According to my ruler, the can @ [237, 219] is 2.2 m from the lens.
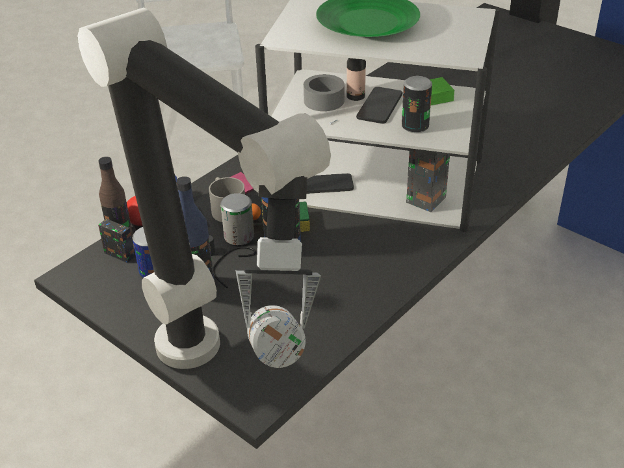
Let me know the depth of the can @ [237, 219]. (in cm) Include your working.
Depth ~ 220.0 cm (your figure)
So the depth is 220.0 cm.
